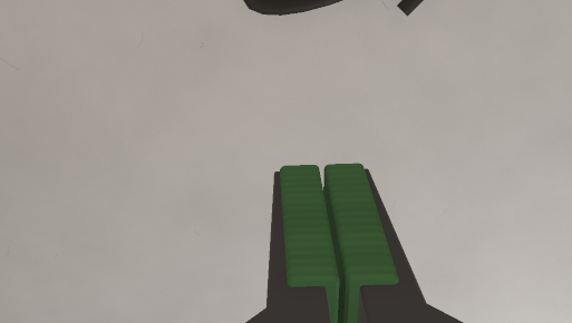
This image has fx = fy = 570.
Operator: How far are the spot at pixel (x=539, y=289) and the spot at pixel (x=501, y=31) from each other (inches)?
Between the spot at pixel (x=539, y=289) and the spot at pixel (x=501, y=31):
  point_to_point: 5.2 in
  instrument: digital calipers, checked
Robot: 5.2 in.
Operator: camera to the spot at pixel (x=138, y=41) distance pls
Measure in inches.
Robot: 8.4 in.
